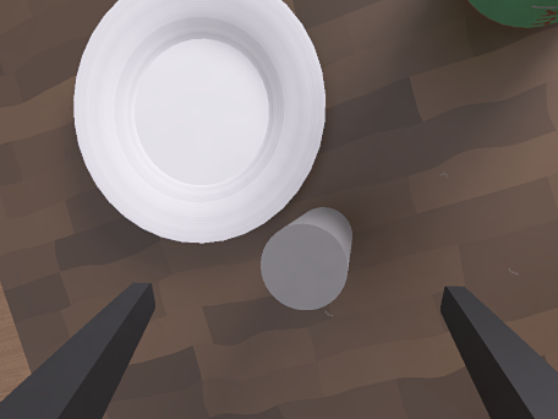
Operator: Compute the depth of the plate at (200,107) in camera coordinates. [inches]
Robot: about 8.7 inches
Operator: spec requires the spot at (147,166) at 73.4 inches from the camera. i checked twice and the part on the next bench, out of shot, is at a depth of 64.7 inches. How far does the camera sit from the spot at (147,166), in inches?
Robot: about 9.1 inches
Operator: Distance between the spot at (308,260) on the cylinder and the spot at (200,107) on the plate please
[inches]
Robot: about 5 inches
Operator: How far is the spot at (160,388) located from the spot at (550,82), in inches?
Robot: about 11.3 inches
